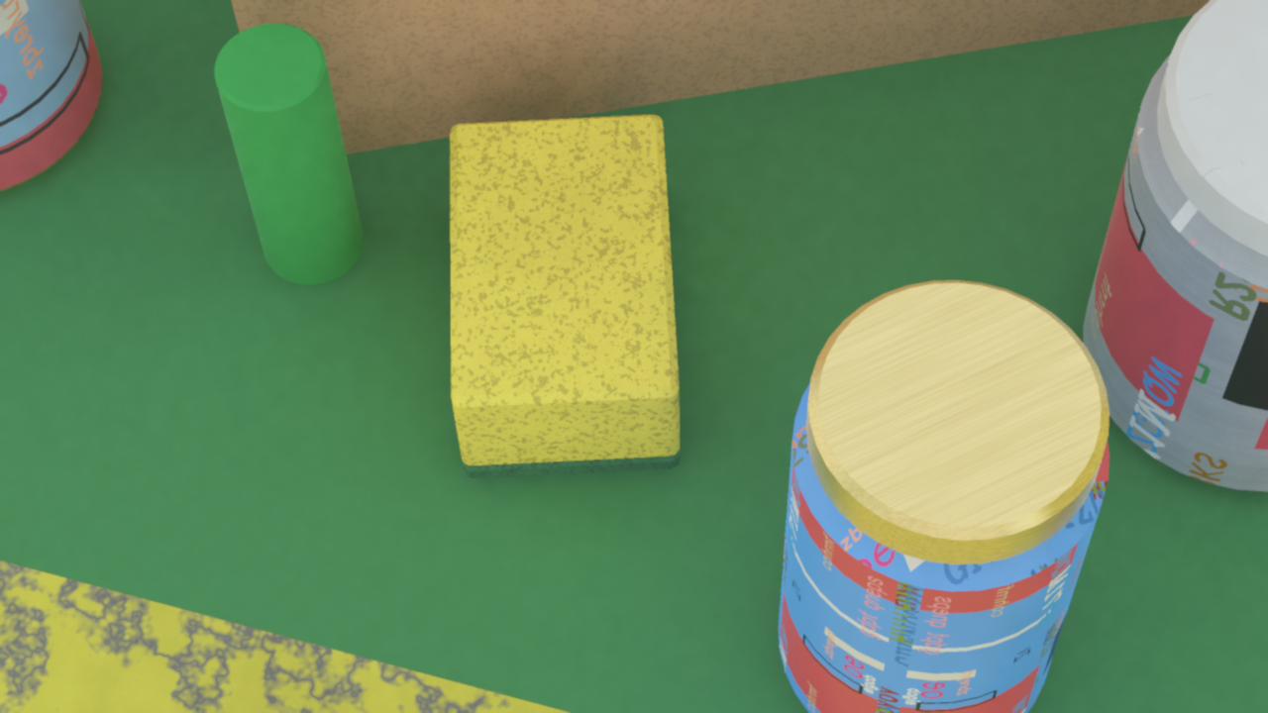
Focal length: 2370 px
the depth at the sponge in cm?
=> About 59.7 centimetres.
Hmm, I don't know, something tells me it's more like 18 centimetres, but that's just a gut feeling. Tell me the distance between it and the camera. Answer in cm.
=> About 59.7 centimetres.
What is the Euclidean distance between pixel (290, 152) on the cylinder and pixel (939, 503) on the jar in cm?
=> About 20.7 centimetres.
